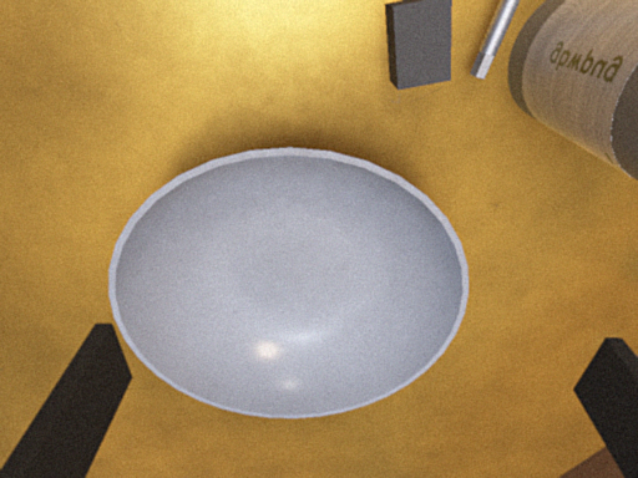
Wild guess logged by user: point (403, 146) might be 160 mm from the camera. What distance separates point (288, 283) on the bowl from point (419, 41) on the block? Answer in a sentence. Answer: Measured in 3D, the distance from point (288, 283) on the bowl to point (419, 41) on the block is 150 mm.
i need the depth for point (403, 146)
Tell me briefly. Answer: The camera sees point (403, 146) at a depth of 206 mm.
